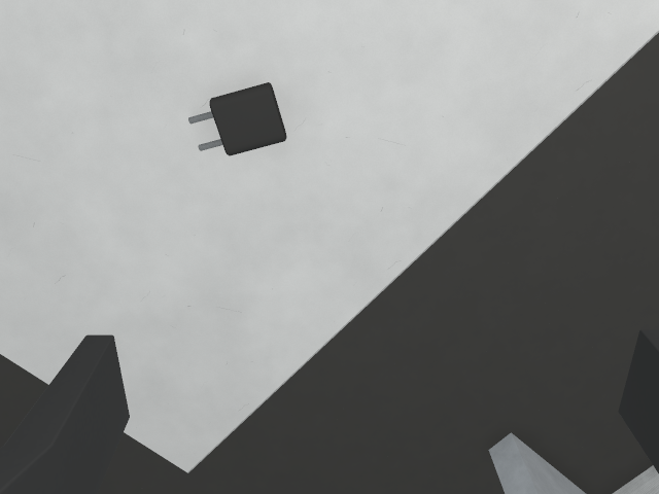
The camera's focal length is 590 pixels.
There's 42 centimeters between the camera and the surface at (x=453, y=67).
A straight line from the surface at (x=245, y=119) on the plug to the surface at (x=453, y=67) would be 15 centimeters long.
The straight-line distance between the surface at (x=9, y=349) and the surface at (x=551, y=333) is 135 centimeters.
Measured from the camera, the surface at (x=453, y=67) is 42 centimeters away.
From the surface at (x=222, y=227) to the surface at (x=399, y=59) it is 18 centimeters.
